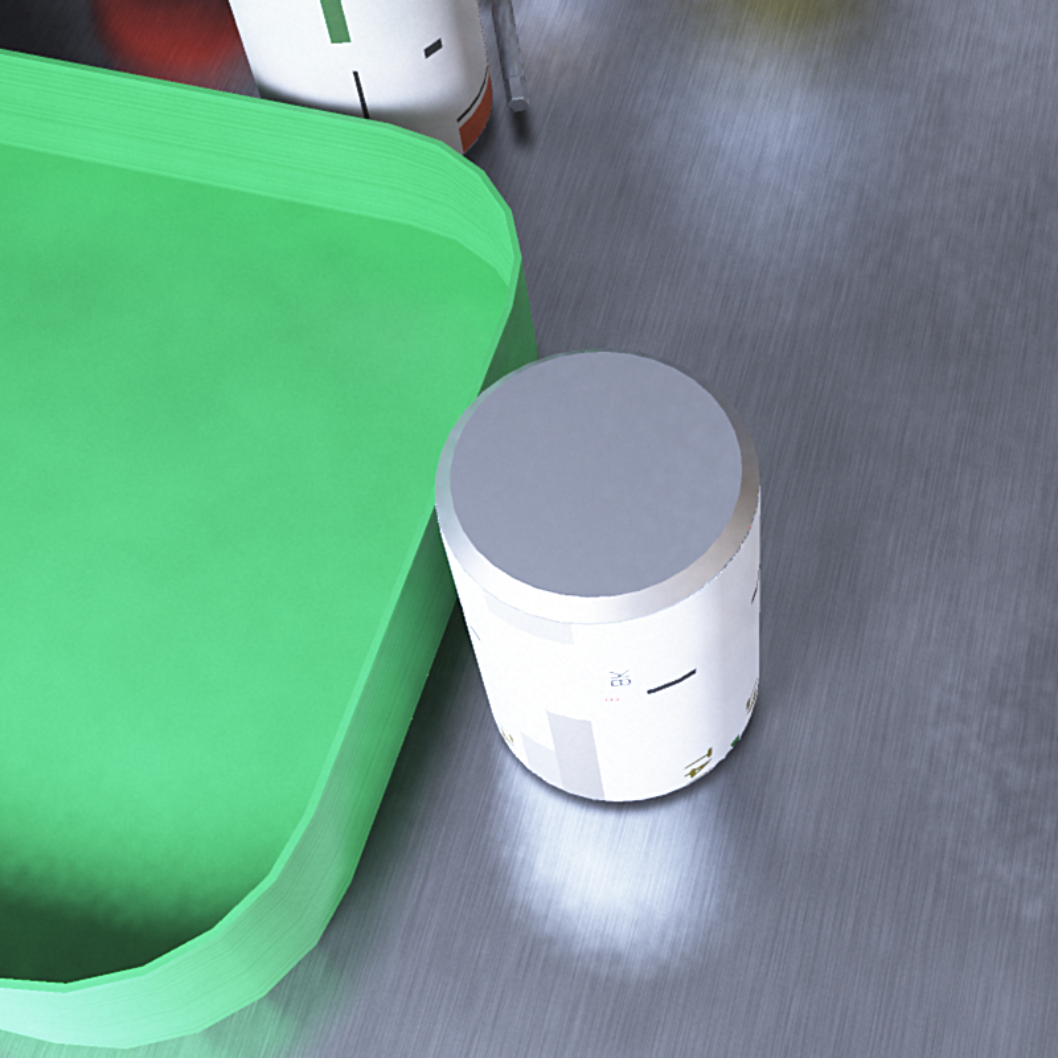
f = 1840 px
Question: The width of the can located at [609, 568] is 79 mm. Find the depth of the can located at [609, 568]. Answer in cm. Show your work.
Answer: Actual size = 7.9 cm (from the question)
Edges: (454, 574), (758, 574)
Size in pixels = 758 − 454 = 304 px
Depth = focal length × actual size / size in pixels = 1840 × 7.9 / 304 = 47.8 cm
